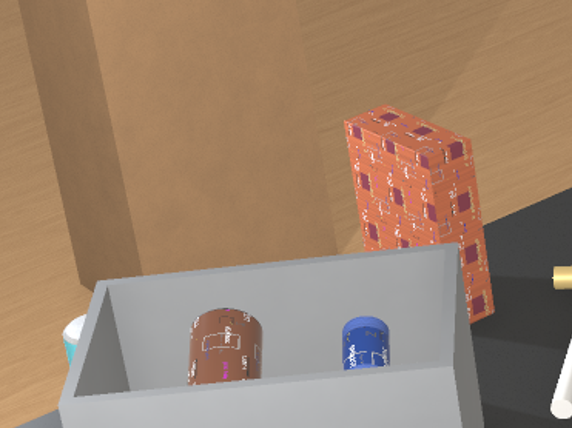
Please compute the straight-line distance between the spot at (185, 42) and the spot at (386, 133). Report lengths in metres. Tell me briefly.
Just about 1.73 metres.
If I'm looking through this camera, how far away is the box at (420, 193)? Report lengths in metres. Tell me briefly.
Close to 2.8 metres.
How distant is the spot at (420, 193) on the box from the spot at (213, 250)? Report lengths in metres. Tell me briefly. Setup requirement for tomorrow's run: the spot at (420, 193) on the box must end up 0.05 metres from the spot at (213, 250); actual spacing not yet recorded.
Roughly 1.91 metres.
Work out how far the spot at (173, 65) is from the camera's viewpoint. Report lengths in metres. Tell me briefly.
About 4.53 metres from the camera.
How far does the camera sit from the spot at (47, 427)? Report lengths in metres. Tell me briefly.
The depth is 2.8 metres.
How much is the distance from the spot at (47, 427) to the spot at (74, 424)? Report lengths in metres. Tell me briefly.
0.42 metres
